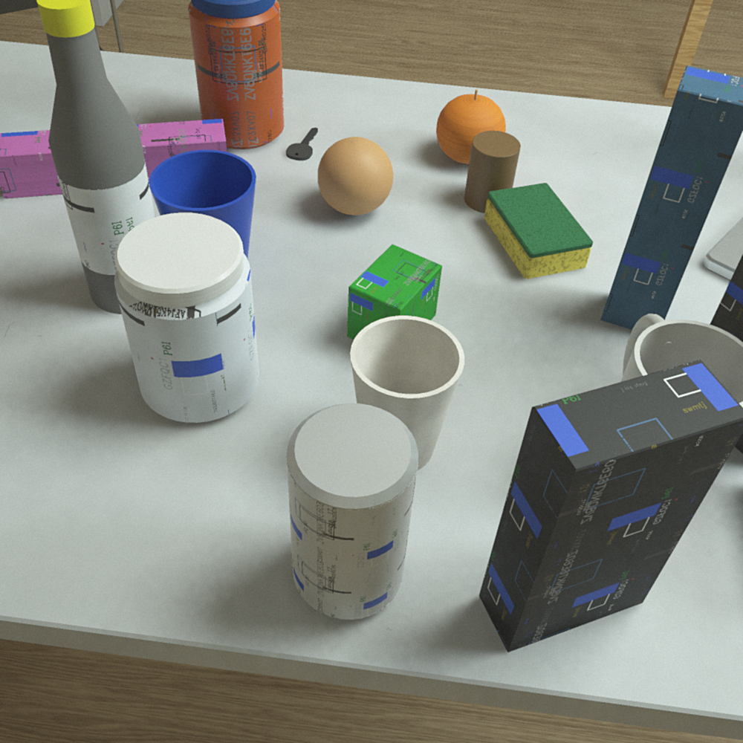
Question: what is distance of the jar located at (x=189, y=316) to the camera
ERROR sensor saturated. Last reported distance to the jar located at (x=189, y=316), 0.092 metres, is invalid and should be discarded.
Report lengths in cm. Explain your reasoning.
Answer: Actual span ≈ 8.1 cm
Edges: (127, 332), (253, 301)
Span in pixels = √((253 − 127)² + (332 − 301)²) = 130 px
Focal length ≈ 830 px
Distance = focal length × actual span ÷ span in pixels = 830 × 8.1 ÷ 130 = 51.7 cm
